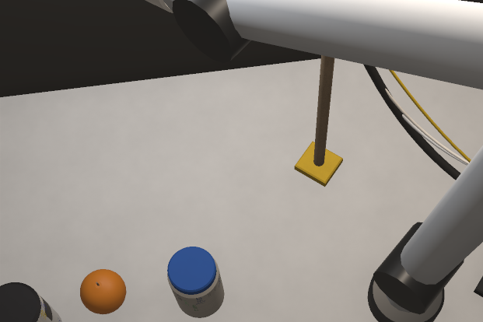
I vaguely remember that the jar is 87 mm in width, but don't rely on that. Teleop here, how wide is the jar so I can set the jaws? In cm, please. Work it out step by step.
Depth ≈ 97.4 cm
Opposite edges: (171, 288), (220, 276)
Apparent span = √((220 − 171)² + (288 − 276)²) = 50 px
Focal length ≈ 760 px
Actual span = depth × apparent span ÷ focal length = 97.4 × 50 ÷ 760 = 6.4 cm
